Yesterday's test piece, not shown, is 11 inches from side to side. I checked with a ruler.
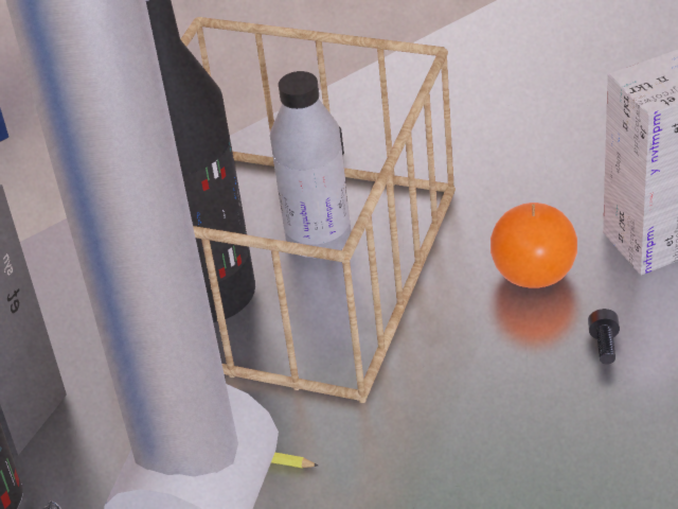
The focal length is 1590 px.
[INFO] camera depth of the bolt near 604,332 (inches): 46.1
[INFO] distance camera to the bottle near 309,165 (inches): 47.9
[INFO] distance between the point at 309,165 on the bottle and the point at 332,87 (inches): 9.7
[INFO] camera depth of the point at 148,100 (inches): 28.9
